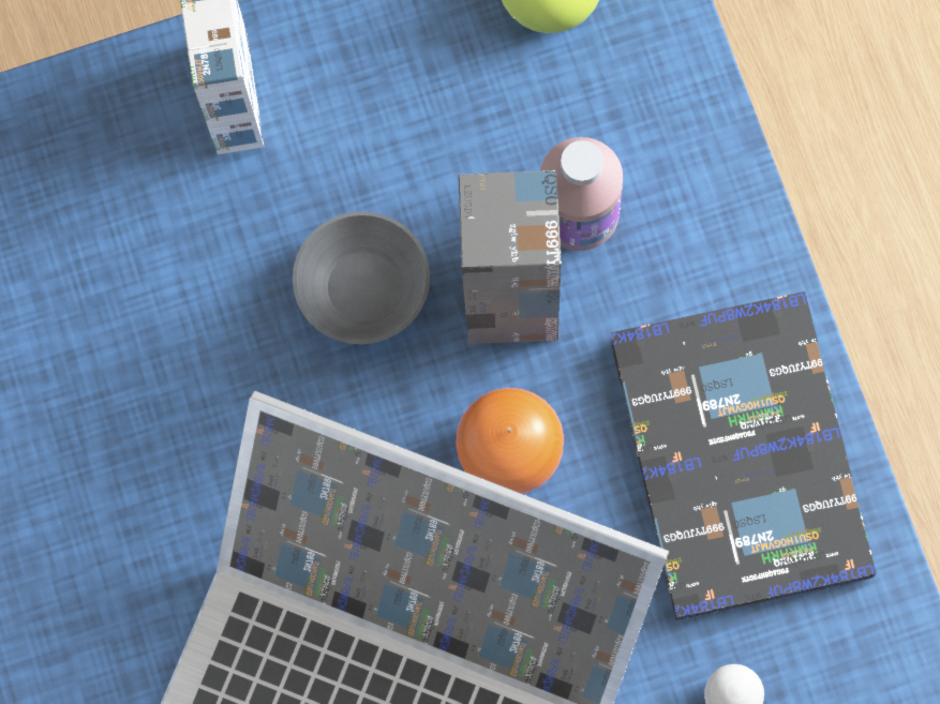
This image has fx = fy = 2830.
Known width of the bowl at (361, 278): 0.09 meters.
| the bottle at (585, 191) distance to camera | 1.81 meters |
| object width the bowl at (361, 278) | 0.09 meters |
